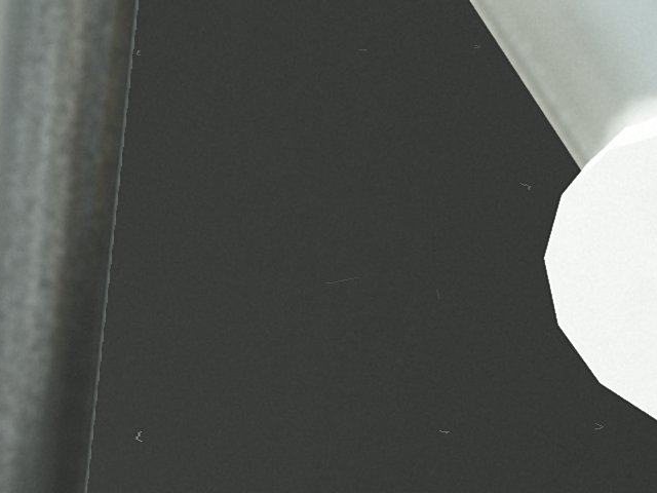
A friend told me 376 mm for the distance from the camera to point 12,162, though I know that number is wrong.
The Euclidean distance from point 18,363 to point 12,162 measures 48 mm.
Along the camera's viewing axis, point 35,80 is 478 mm out.
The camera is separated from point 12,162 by 487 mm.
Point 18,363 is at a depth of 512 mm.
